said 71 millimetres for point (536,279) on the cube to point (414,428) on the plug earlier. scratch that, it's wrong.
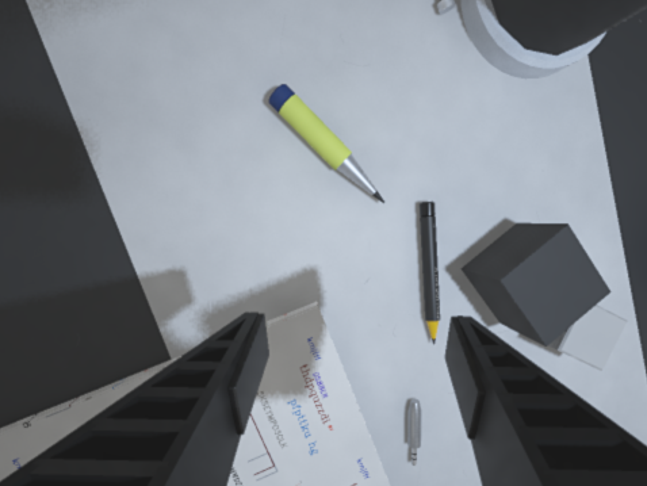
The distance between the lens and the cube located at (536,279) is 191 millimetres.
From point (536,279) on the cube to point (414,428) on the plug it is 121 millimetres.
